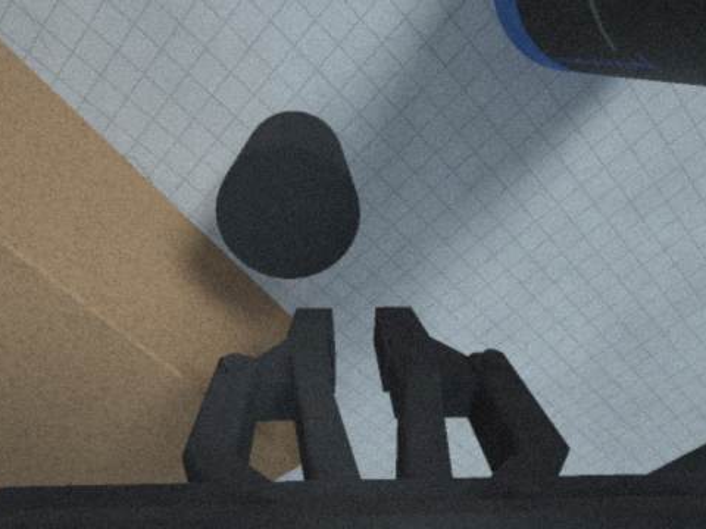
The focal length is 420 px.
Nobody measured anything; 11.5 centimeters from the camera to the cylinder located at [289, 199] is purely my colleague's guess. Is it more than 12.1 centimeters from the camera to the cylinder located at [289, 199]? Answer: nope
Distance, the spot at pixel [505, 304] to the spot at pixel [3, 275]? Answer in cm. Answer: 17.9
